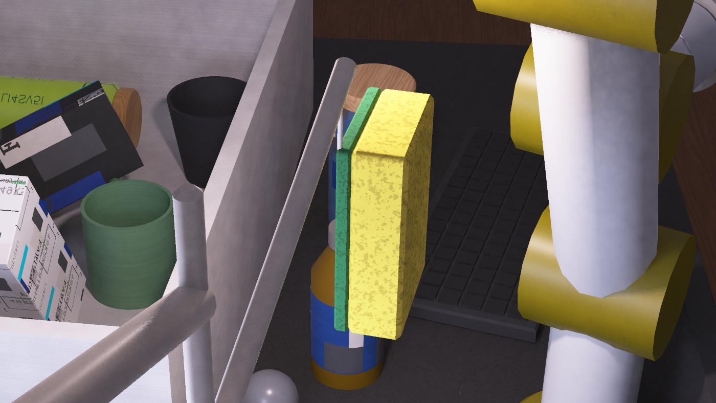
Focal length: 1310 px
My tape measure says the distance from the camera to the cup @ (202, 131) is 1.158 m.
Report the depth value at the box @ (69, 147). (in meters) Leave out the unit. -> 1.09
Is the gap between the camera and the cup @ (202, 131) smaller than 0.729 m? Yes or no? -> no
